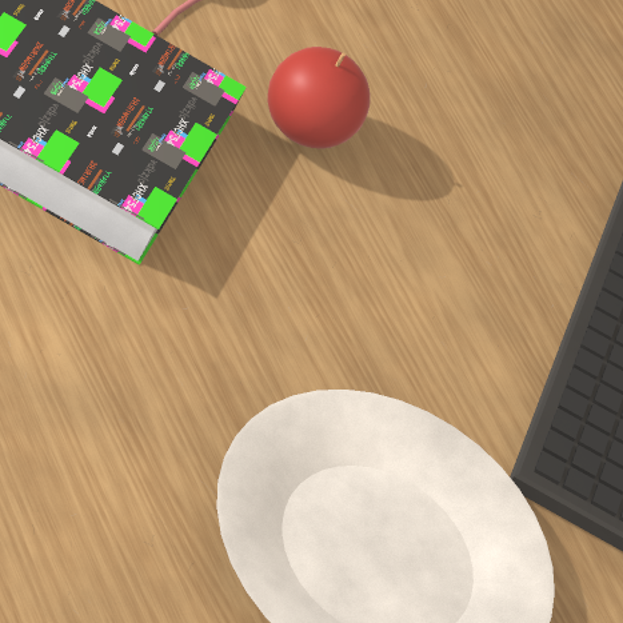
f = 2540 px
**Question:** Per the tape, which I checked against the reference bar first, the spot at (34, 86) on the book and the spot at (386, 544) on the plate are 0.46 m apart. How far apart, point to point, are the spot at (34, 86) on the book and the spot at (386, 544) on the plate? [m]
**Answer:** 0.46 m

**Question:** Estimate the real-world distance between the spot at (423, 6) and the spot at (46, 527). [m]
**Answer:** 0.75 m

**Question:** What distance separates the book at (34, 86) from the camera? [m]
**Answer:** 2.01 m

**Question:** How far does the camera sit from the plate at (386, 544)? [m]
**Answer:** 1.9 m

